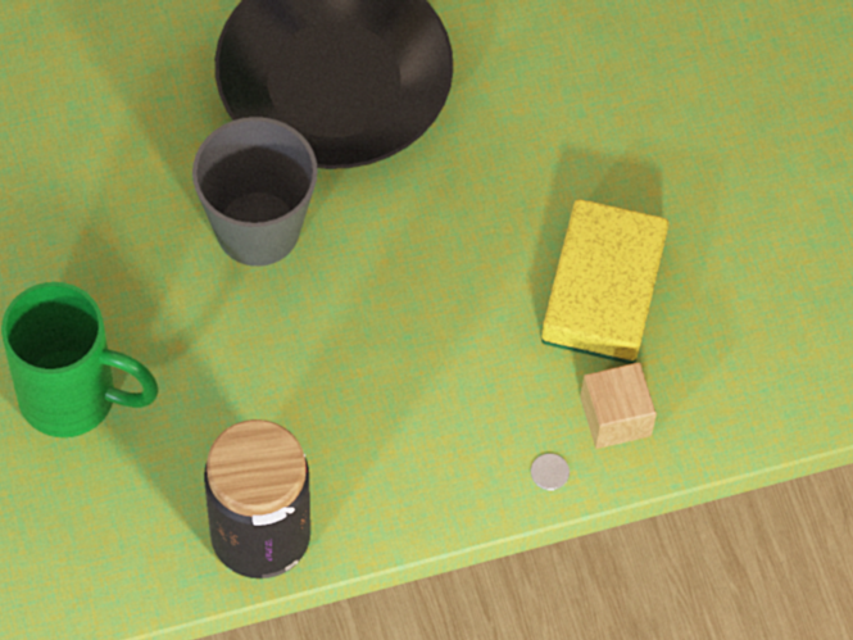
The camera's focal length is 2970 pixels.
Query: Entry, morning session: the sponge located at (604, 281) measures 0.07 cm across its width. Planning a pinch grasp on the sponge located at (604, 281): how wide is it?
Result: I think there's been a mix-up: it looks like 0.07 m, not 0.07 cm.
